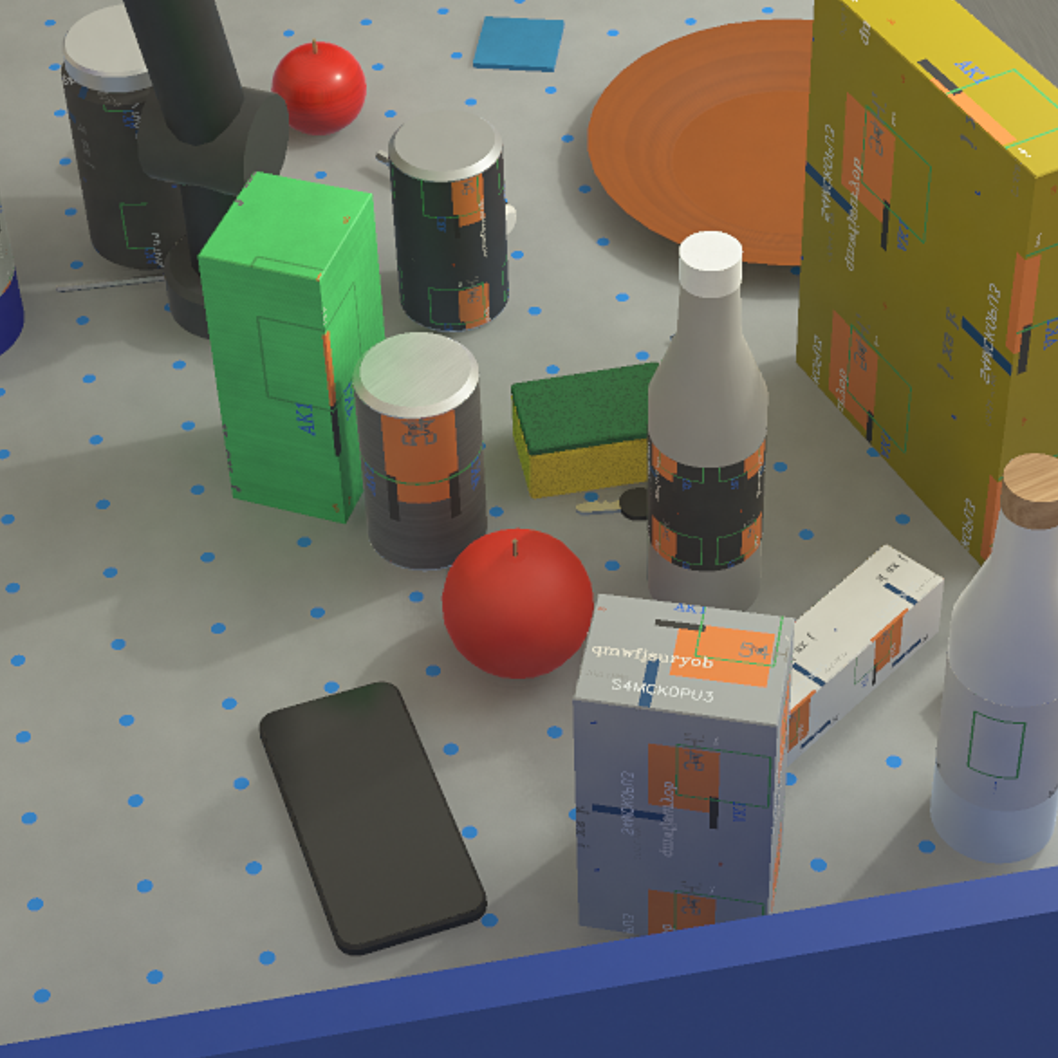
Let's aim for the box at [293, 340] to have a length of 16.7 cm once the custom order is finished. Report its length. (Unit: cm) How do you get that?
Distance from the camera ≈ 145.5 cm
Edge pixels: (281, 177), (310, 515)
Size in the image = √((310 - 281)² + (515 - 177)²) = 339 px
Focal length ≈ 2680 px
True size = distance from the camera · size in the image / focal length = 145.5 · 339 / 2680 = 18.4 cm
